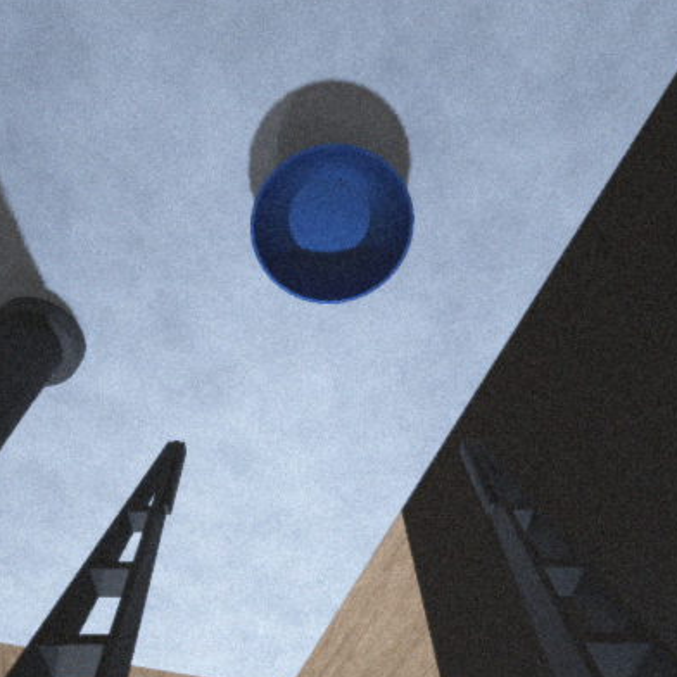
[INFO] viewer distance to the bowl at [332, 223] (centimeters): 42.3
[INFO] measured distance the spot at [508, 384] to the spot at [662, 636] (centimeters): 48.6
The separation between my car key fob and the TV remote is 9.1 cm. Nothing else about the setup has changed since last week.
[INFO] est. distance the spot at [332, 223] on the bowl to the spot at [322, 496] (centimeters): 32.9
